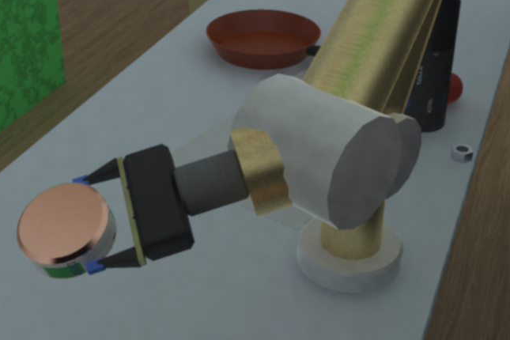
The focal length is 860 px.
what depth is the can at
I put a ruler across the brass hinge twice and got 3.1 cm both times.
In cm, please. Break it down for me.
Actual size: about 8.3 cm
Edges: (28, 258), (105, 201)
Size in the image = sqrt((105 - 28)^2 + (258 - 201)^2) = 96 px
Depth = focal length * actual size / size in the image = 860 * 8.3 / 96 = 74.4 cm
